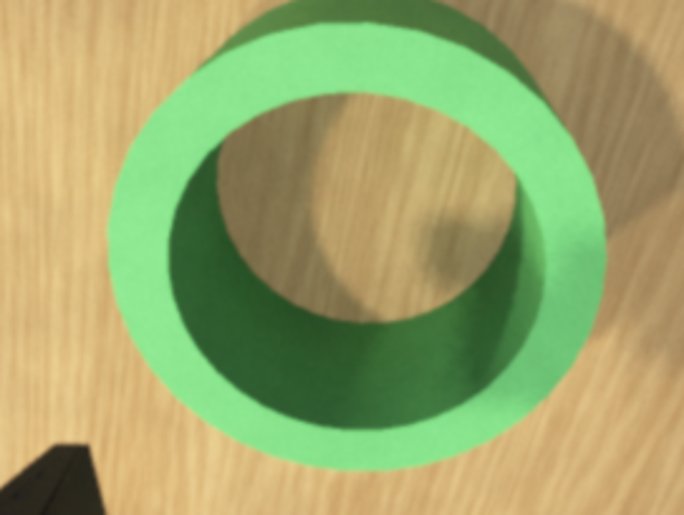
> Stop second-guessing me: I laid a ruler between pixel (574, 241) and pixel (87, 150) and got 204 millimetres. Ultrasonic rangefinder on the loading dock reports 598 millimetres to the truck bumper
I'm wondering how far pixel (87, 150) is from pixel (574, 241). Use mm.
204
